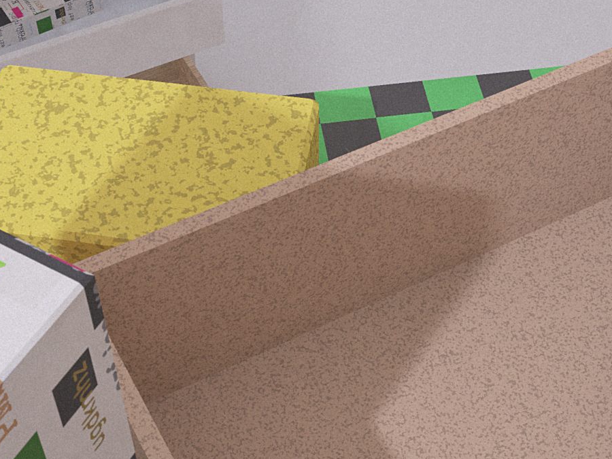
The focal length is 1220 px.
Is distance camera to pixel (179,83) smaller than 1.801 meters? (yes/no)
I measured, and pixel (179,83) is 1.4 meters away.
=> yes
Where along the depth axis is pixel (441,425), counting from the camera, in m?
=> 0.316 meters
